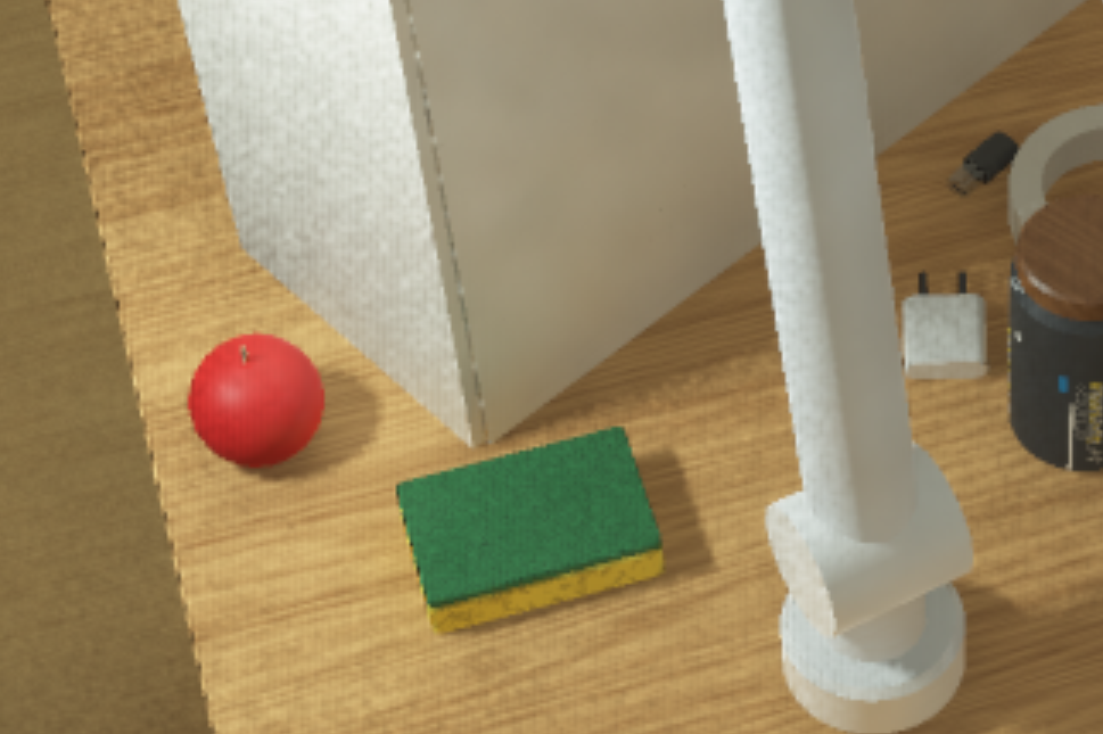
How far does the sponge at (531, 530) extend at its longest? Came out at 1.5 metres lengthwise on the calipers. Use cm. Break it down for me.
1.5 metres can't be right, so I'll go by the picture.
Depth ≈ 153.6 cm
Edge pixels: (416, 559), (647, 497)
Size in the image = √((647 - 416)² + (559 - 497)²) = 239 px
Focal length ≈ 3380 px
Physical size = depth · size in the image / focal length = 153.6 · 239 / 3380 = 10.9 cm
